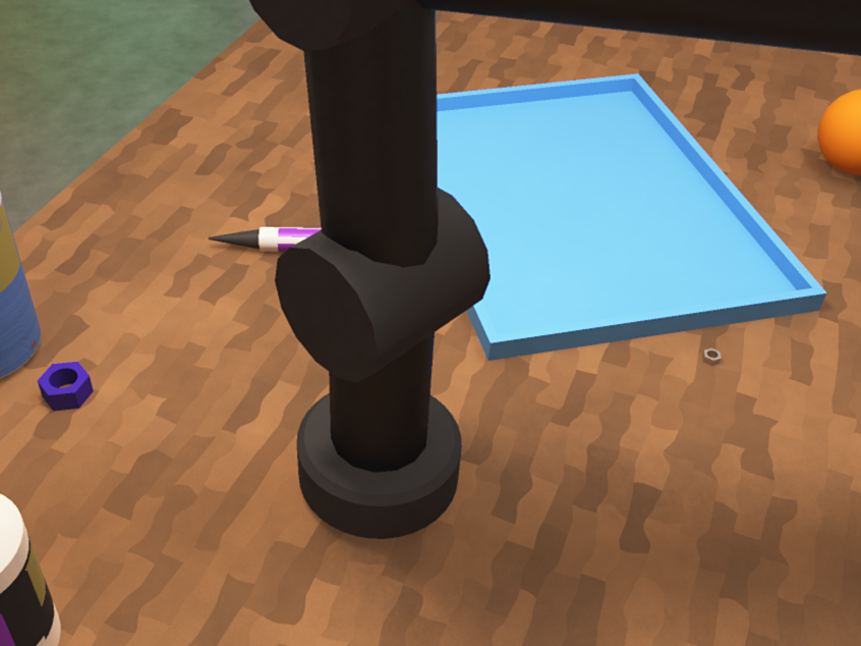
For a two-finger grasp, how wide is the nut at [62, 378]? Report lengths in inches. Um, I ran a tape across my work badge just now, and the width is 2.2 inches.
1.1 inches
